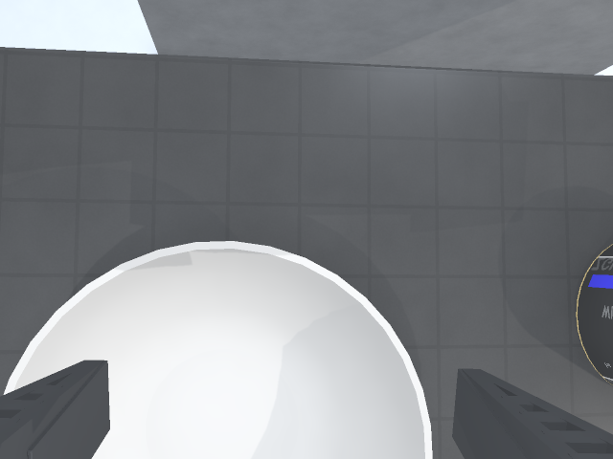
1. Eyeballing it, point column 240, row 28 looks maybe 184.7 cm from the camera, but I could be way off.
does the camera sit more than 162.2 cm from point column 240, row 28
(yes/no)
No.
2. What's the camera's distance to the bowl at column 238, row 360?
23.7 cm.
